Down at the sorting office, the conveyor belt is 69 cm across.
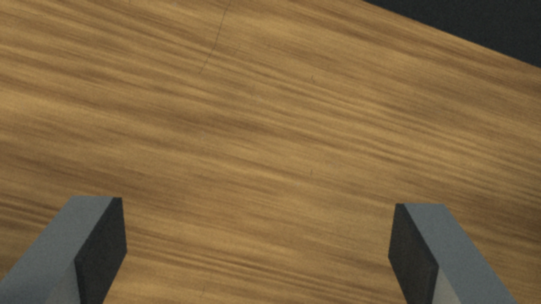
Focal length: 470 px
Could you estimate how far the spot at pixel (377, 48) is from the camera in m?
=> 0.235 m
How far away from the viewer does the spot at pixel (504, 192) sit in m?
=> 0.238 m
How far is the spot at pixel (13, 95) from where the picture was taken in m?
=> 0.189 m
